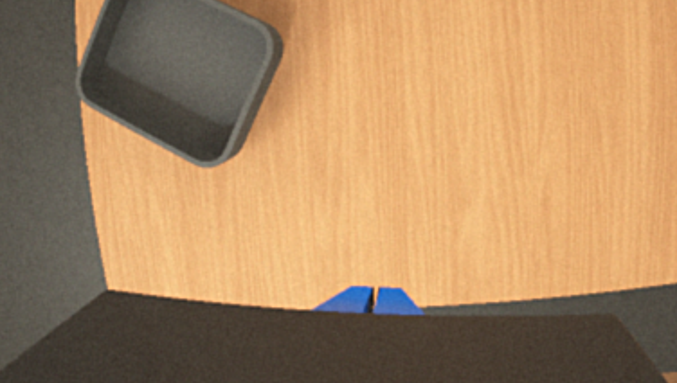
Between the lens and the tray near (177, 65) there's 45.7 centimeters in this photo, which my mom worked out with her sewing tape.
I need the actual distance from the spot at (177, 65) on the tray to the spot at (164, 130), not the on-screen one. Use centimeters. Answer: 5.4 centimeters
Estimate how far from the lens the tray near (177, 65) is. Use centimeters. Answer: 45.7 centimeters
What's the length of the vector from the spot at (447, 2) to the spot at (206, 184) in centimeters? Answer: 24.6 centimeters
